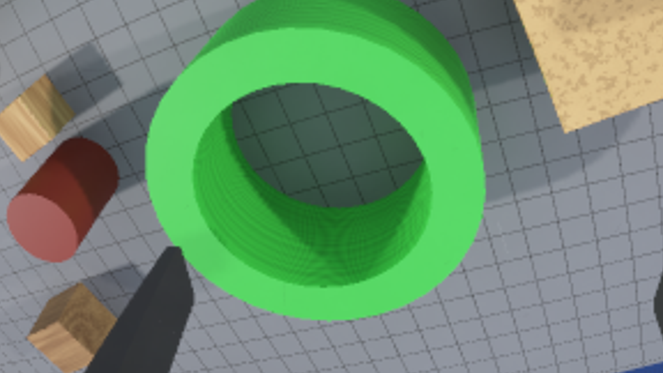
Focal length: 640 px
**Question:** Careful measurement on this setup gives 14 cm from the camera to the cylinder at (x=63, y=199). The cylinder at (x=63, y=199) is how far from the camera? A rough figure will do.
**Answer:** 14 cm

